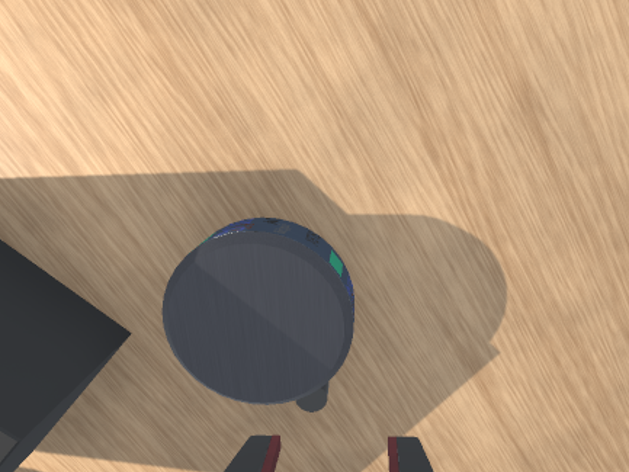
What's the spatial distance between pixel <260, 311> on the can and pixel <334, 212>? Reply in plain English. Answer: Somewhere around 5.9 centimeters.
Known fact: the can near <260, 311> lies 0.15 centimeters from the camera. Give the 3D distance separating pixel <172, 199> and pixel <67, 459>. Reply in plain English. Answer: I get 17.4 centimeters.
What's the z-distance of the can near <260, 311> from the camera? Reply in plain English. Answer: I think there's been a mix-up: it looks like 19.6 centimeters, not 0.15 centimeters.
